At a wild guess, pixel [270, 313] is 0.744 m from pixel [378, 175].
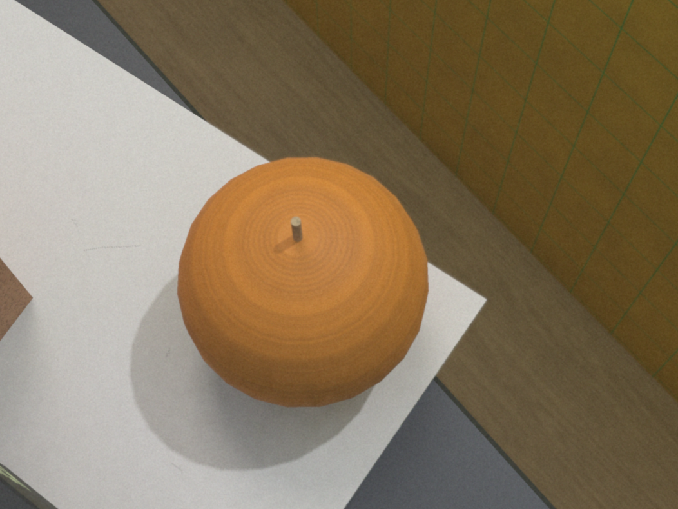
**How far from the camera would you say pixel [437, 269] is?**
0.338 m

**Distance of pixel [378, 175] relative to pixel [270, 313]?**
0.849 m

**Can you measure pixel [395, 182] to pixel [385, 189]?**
0.815 m

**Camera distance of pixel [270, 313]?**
0.27 m

